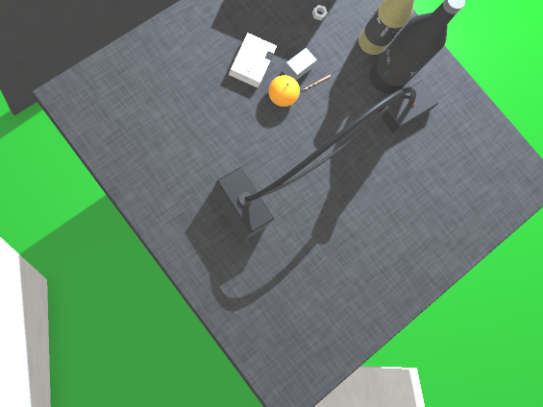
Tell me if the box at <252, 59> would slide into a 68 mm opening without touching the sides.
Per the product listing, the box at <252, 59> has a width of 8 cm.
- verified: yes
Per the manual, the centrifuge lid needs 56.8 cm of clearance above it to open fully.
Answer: no
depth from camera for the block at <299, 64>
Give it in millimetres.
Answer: 1716 mm
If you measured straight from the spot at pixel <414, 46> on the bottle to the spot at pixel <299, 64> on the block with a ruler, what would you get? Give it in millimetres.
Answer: 302 mm
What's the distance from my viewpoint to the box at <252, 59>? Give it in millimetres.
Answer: 1721 mm
